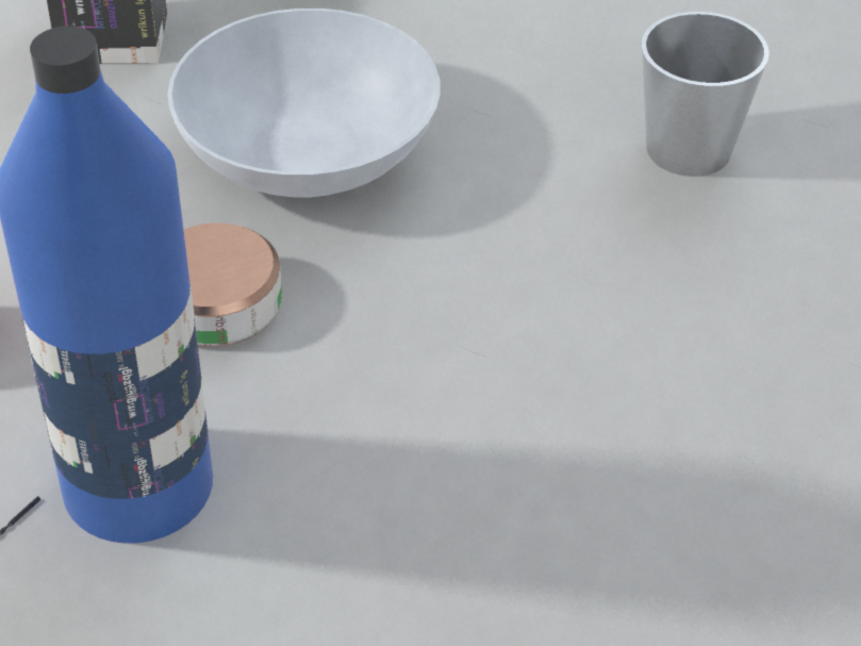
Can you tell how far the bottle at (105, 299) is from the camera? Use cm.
Approximately 79 cm.
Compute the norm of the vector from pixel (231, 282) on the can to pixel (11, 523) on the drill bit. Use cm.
It's about 20 cm.
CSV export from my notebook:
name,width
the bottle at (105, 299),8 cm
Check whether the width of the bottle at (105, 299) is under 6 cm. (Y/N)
N
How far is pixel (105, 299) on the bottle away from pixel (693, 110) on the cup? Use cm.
It comes to 44 cm.
